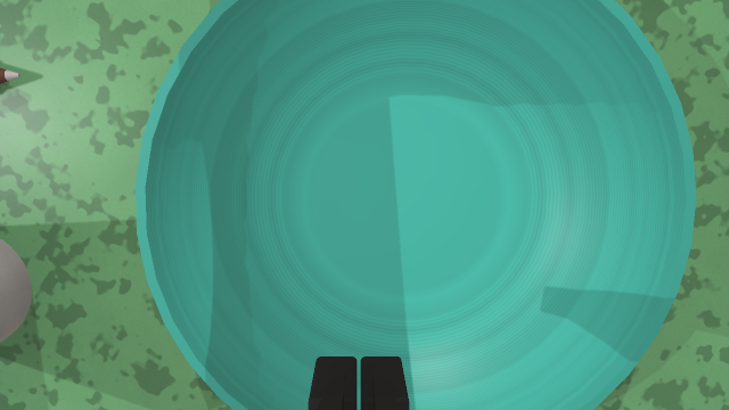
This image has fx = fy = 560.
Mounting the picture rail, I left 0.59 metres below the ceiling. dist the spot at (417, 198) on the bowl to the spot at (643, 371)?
0.114 metres.
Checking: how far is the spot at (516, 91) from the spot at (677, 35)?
0.064 metres.
